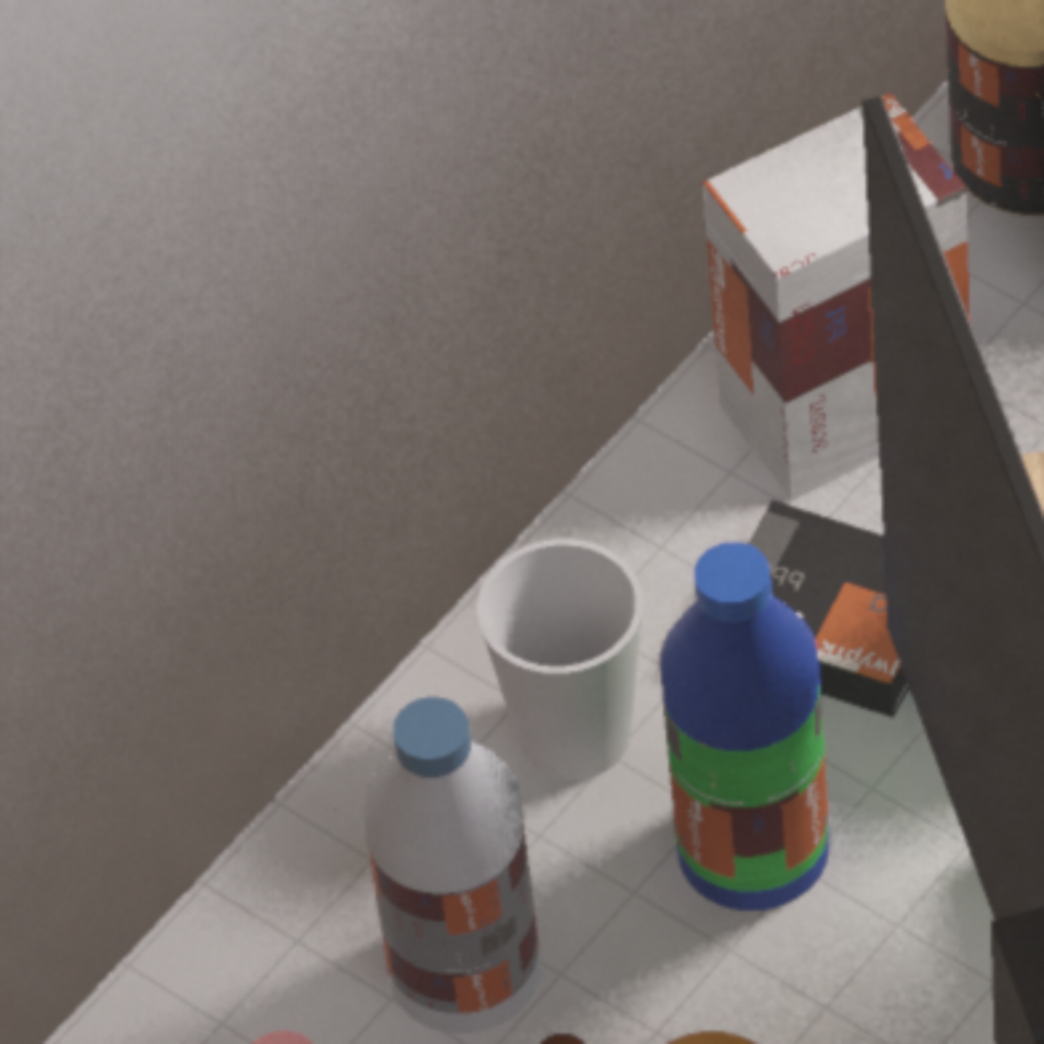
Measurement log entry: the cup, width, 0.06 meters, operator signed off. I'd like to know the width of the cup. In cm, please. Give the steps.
True size ≈ 6.0 cm, as given
So the width is 6.0 cm.
